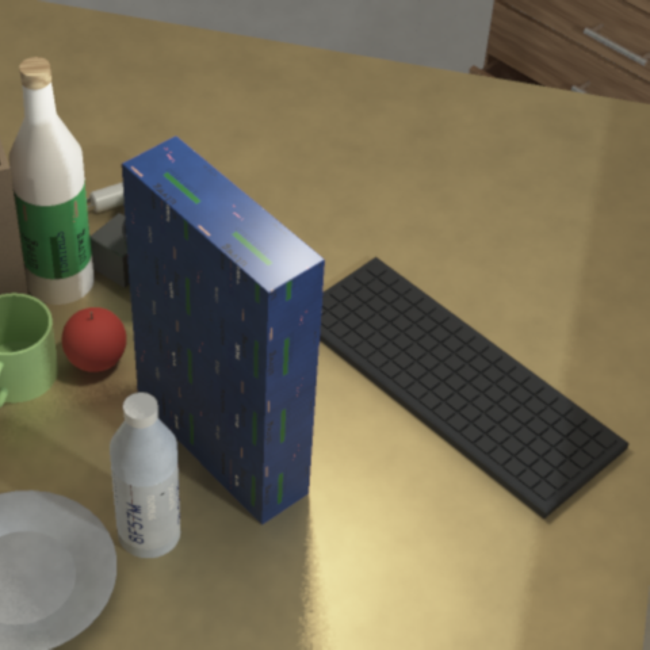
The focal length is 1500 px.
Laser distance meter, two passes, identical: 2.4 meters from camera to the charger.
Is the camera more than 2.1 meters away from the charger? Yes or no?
yes
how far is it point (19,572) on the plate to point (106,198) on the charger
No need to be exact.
Straight line: 0.7 meters.
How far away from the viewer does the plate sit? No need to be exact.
Depth: 2 meters.
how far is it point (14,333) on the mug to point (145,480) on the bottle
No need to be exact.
Straight line: 0.5 meters.
